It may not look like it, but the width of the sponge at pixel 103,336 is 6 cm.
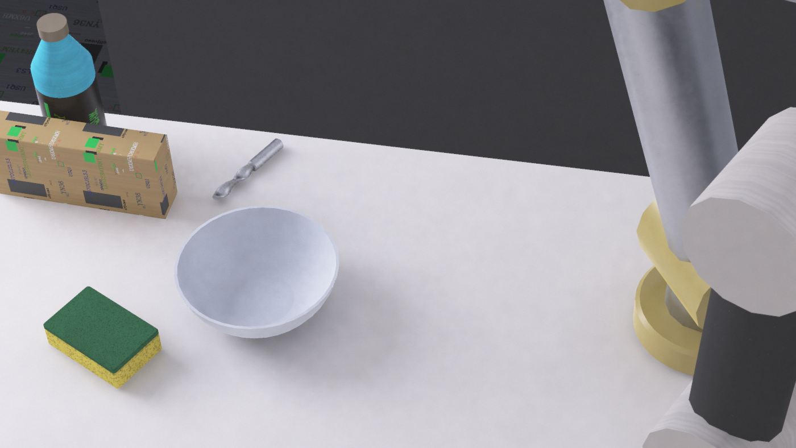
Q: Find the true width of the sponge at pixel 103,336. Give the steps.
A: Actual size ≈ 6.0 cm (as stated)
Answer: 6.0 cm
